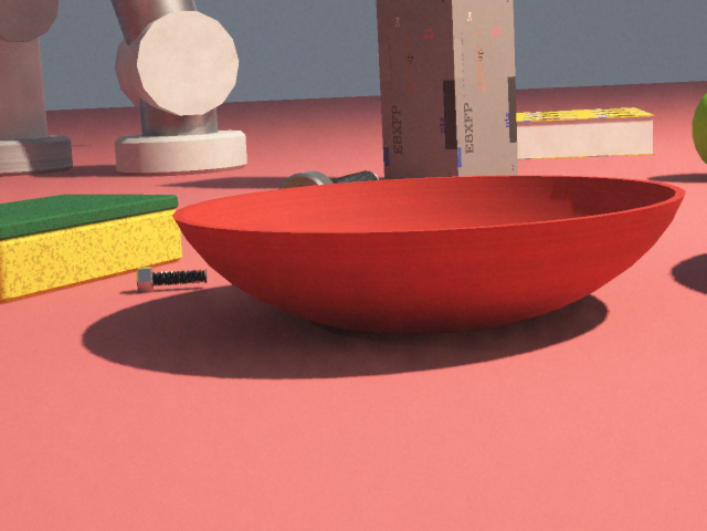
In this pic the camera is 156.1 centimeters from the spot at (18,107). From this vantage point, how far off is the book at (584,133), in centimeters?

136.2

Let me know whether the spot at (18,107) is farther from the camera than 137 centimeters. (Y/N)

Y

